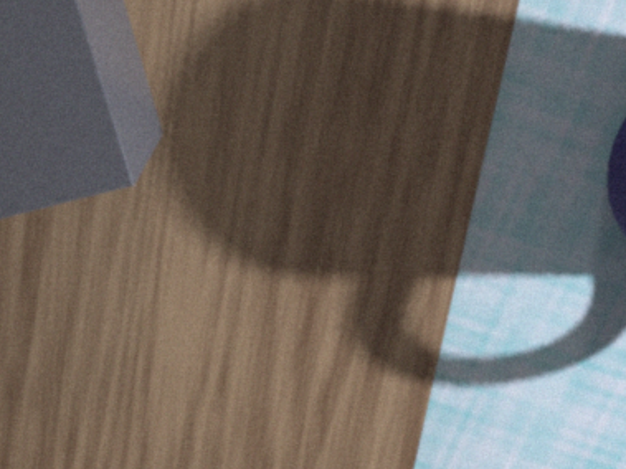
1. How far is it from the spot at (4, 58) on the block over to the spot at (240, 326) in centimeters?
roughly 13.5 centimeters
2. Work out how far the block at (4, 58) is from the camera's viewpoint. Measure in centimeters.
24.1 centimeters, roughly.
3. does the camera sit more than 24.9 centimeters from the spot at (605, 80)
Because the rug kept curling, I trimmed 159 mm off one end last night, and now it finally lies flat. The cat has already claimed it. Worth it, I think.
yes
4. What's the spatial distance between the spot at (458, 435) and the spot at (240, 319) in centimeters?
approx 9.2 centimeters
